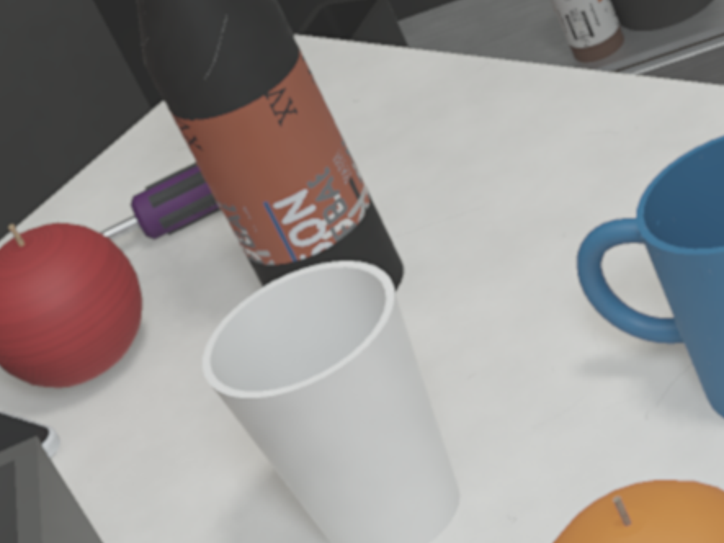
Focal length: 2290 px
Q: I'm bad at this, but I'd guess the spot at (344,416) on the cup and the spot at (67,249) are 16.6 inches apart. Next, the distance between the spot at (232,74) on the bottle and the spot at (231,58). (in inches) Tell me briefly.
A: Straight line: 0.3 inches.
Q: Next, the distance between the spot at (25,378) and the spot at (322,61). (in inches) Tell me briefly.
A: Roughly 10.8 inches in a straight line.
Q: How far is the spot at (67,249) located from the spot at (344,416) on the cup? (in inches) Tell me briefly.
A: About 9.6 inches, straight-line.
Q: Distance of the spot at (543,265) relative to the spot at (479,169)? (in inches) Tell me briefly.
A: Somewhere around 3.9 inches.
